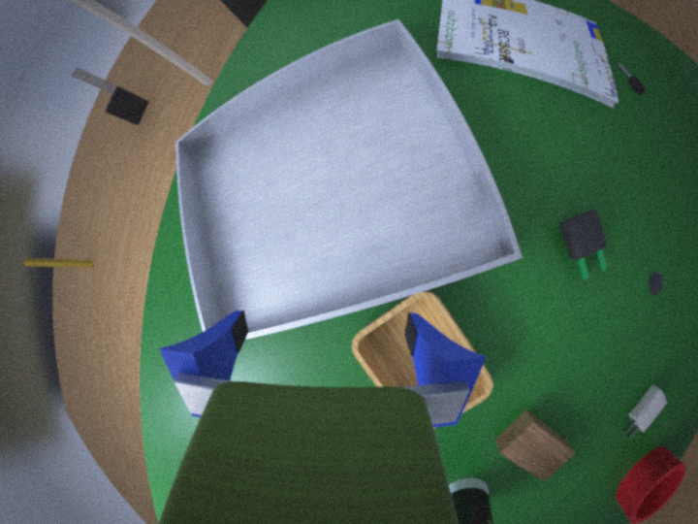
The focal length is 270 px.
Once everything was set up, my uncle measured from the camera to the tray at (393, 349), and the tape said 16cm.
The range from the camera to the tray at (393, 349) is 16cm.
